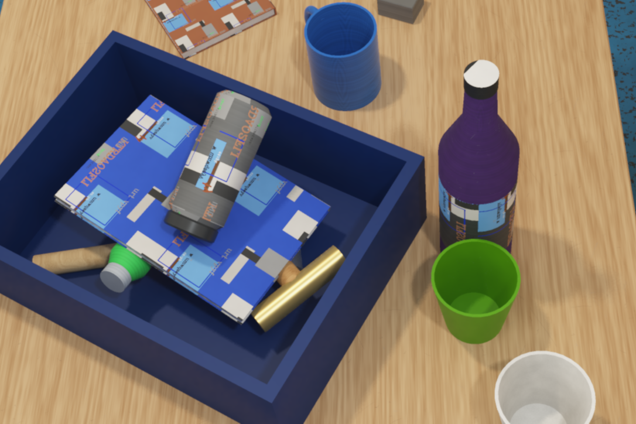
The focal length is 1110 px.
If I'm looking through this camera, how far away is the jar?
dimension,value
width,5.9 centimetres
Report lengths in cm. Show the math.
Physical size = 5.9 cm (as stated)
Edges: (190, 153), (244, 177)
Size in pixels = √((244 − 190)² + (177 − 153)²) = 59 px
Distance = focal length × physical size ÷ size in pixels = 1110 × 5.9 ÷ 59 = 111.0 cm
